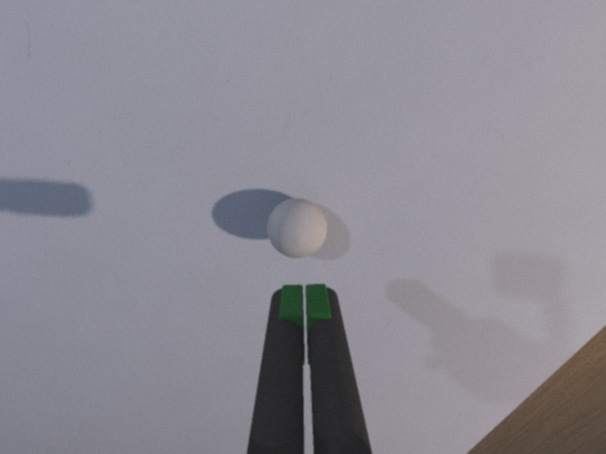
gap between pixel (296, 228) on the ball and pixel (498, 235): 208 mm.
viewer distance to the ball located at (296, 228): 205 mm
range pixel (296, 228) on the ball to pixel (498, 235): 208 mm
